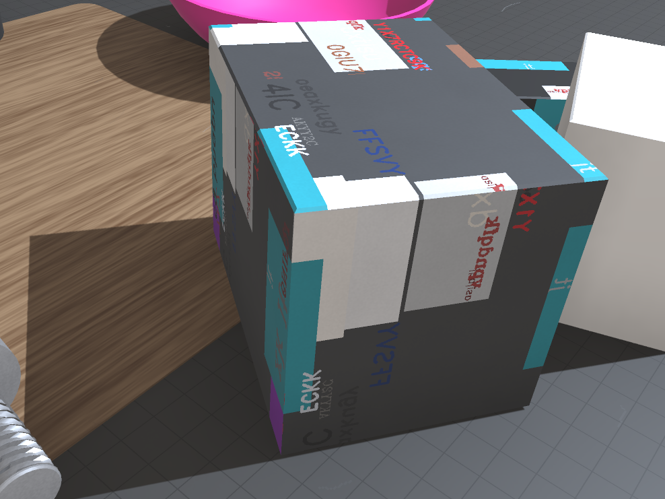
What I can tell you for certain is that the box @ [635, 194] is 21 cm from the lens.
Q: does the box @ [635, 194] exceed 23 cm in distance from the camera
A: no
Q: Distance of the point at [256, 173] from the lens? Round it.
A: 18 cm
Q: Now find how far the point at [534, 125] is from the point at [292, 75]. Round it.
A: 6 cm
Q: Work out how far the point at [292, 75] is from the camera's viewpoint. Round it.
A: 20 cm
